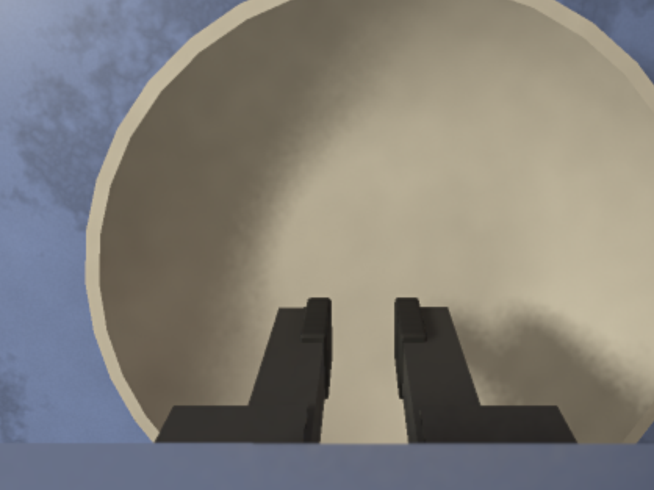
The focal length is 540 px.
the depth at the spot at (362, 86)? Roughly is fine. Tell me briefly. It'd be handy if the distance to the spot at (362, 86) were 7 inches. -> 5 inches.
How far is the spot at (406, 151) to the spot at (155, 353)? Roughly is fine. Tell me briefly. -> 3 inches or so.
